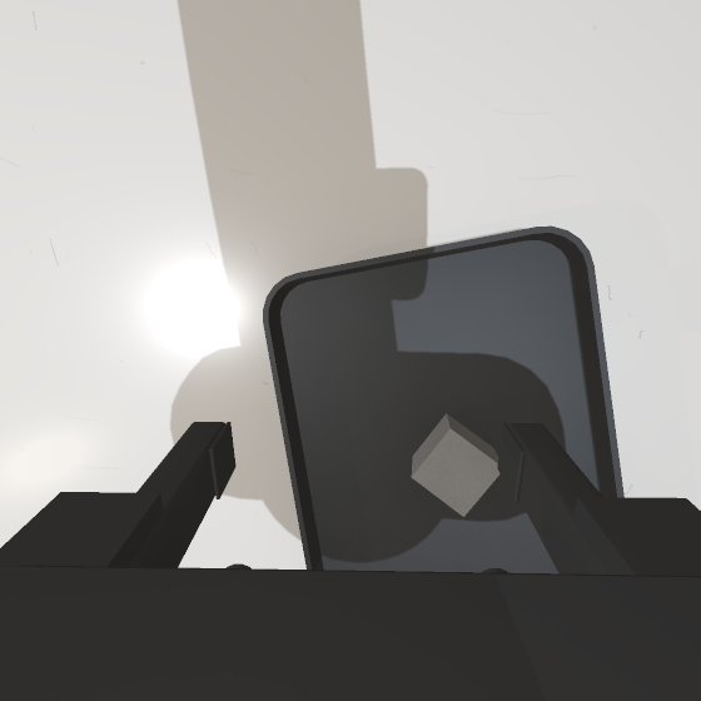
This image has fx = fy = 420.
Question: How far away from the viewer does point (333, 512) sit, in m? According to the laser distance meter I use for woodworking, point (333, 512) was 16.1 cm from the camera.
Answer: 0.161

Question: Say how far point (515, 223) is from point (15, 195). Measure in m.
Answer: 0.202

